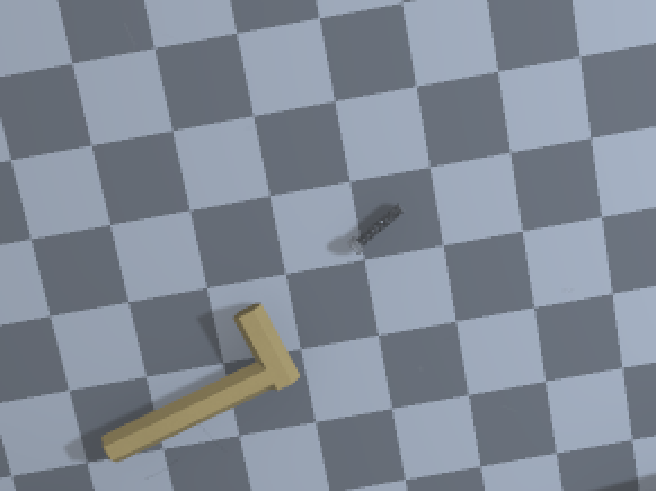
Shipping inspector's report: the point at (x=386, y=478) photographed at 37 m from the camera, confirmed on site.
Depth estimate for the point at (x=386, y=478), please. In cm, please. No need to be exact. That 37 m doesn't fit this picture. I'd estimate 37cm.
